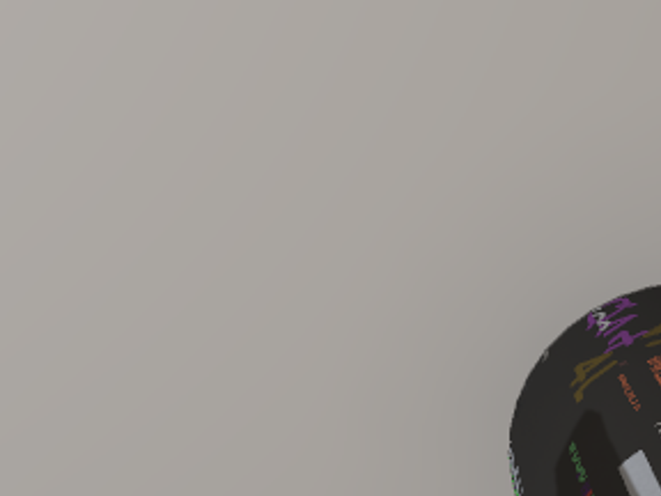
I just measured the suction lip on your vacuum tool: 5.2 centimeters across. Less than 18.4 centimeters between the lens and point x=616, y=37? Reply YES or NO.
NO
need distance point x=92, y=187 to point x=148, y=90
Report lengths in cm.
2.1 centimeters
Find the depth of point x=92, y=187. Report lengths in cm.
23 centimeters
